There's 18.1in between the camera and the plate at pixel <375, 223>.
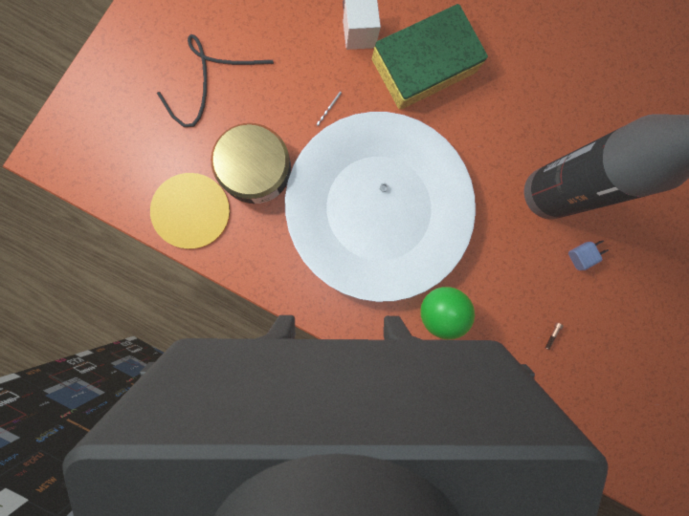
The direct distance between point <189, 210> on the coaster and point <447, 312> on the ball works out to 13.5in.
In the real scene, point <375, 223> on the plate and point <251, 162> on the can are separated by 6.8in, point to point.
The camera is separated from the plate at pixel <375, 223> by 18.1in.
